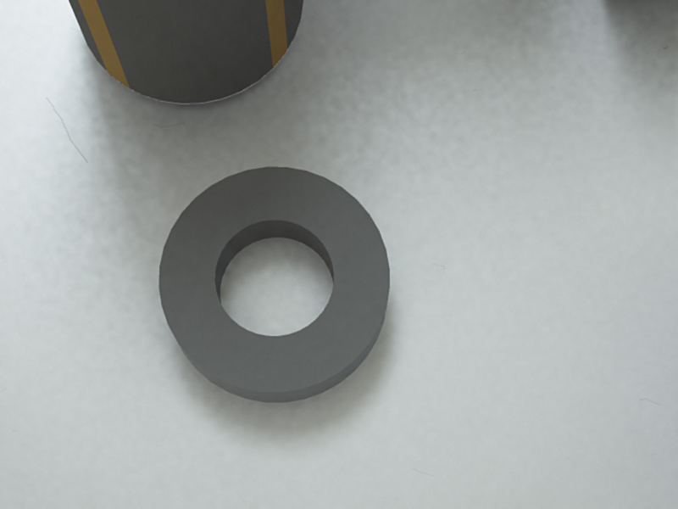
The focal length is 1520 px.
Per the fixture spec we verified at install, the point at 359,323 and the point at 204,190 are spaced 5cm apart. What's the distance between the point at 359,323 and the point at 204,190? 5cm
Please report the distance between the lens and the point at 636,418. 37cm
